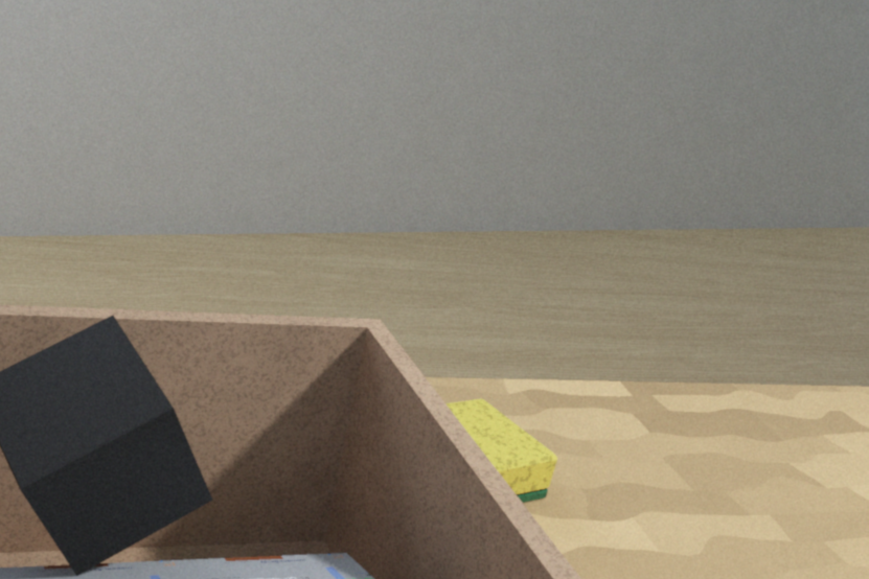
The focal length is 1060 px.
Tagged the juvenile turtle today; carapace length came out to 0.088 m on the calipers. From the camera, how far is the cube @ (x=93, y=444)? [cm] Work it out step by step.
Real size ≈ 7.4 cm
Opposite edges: (46, 348), (142, 539)
Apparent size = √((142 - 46)² + (539 - 348)²) = 214 px
Depth = focal length · real size / apparent size = 1060 · 7.4 / 214 = 36.7 cm
